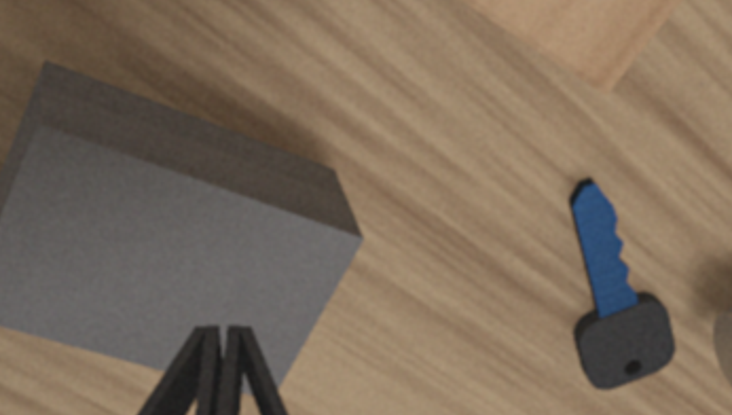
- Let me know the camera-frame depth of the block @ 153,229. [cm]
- 15.2 centimetres
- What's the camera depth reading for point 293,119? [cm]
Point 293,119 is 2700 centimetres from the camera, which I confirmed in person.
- Roughly 17.5 centimetres. The 2700 centimetres figure must have the wrong number or unit.
